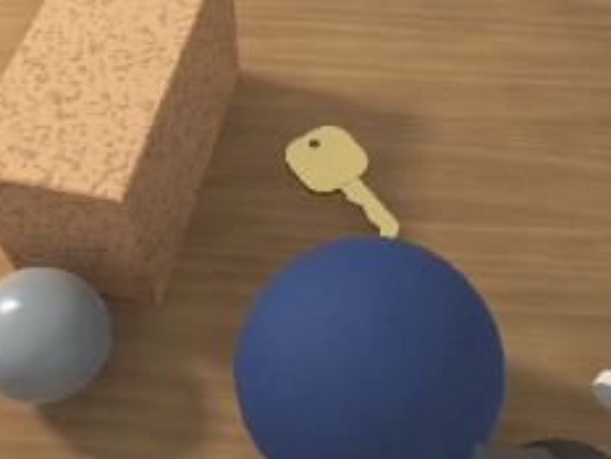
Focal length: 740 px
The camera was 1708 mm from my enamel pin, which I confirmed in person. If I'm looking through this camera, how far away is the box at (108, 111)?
207 mm
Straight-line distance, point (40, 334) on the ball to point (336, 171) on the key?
121 mm
